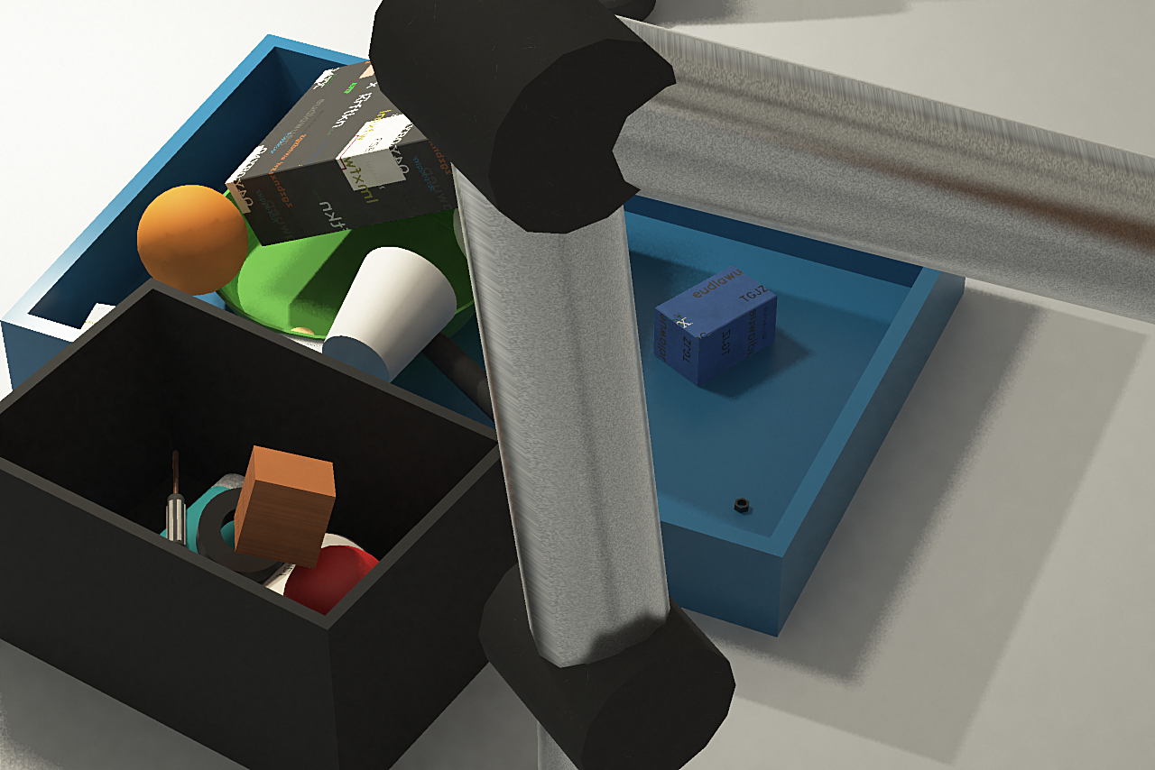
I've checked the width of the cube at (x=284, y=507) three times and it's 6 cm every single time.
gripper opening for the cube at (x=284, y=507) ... 6 cm
